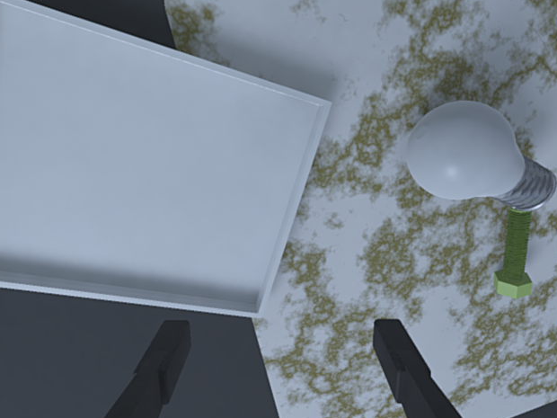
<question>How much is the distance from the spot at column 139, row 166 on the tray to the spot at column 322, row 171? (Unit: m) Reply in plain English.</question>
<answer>I'd say 0.09 meters.</answer>
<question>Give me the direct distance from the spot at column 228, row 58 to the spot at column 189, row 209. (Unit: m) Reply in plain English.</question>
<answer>~0.07 meters</answer>
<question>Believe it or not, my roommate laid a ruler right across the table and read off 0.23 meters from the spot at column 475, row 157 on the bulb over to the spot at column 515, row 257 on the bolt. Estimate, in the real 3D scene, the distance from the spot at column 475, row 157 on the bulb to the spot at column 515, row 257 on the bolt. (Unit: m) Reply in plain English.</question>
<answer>It's 0.23 meters, as stated.</answer>
